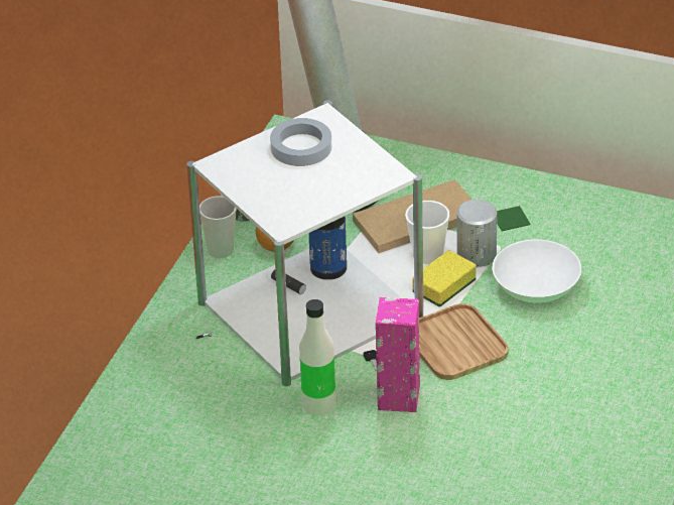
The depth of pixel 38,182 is 6.32 meters.
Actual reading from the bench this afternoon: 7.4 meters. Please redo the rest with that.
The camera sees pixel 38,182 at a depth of 7.4 meters.
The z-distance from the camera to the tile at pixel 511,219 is 6.1 meters.
